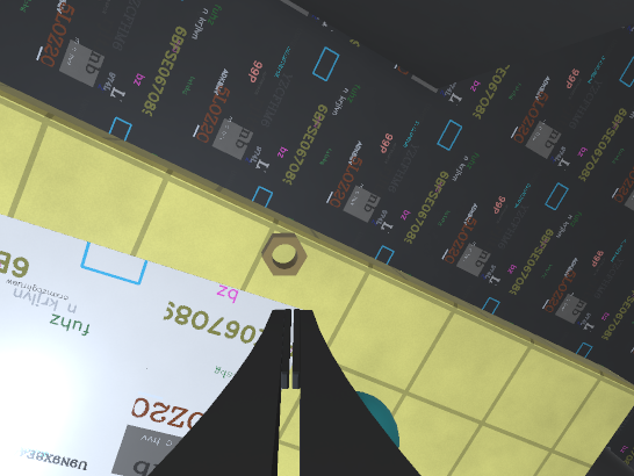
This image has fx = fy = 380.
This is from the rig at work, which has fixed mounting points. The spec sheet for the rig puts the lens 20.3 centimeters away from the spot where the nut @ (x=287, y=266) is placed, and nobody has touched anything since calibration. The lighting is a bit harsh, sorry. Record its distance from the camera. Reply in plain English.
Depth: 20.3 centimeters.
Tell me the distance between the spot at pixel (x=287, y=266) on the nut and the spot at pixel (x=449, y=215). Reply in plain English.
It comes to 83.7 centimeters.
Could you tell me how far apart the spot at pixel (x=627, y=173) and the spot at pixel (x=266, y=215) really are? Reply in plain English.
I get 116.7 centimeters.
